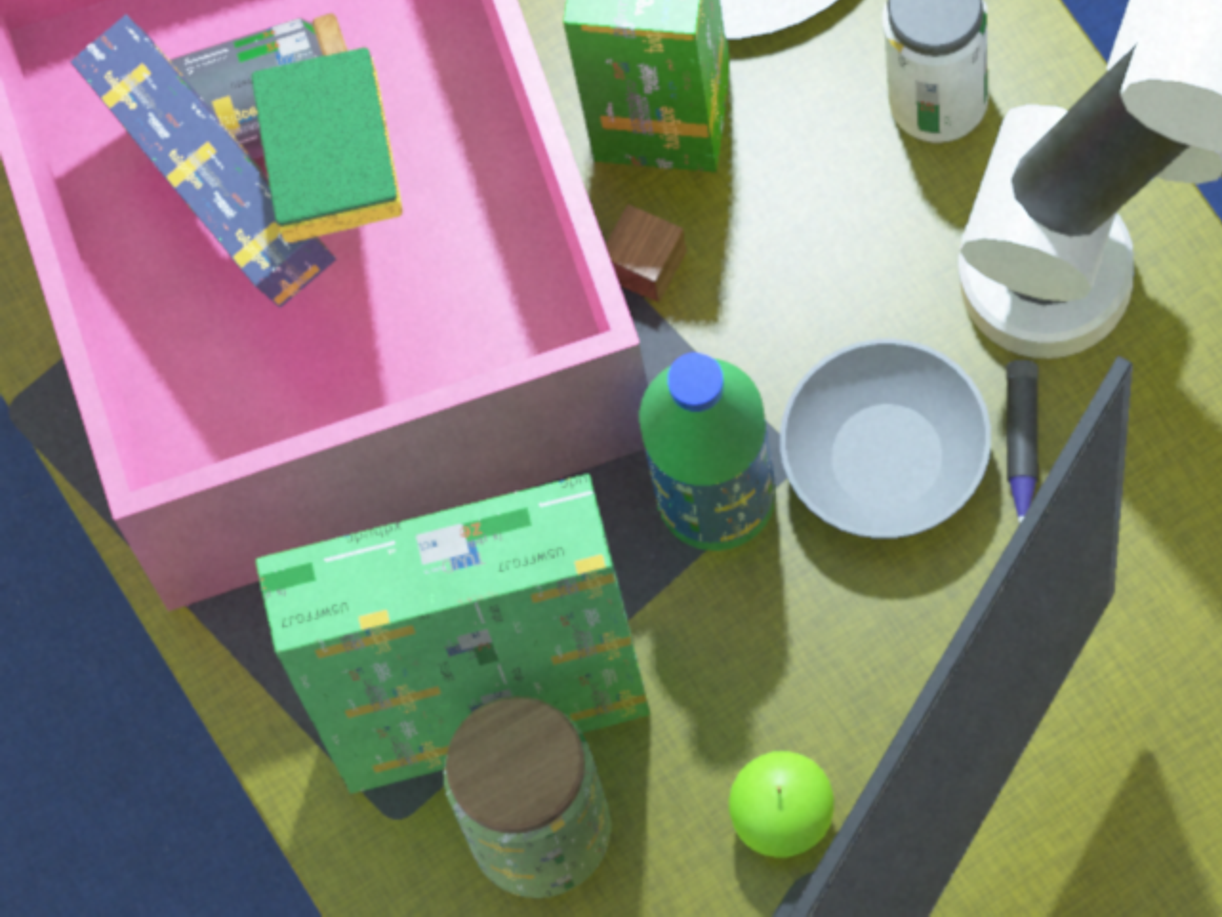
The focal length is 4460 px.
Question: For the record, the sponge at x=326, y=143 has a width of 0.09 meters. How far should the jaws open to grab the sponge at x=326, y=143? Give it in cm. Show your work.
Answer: True size ≈ 9.0 cm (as stated)
No estimate is needed, so the answer is 9.0 cm.
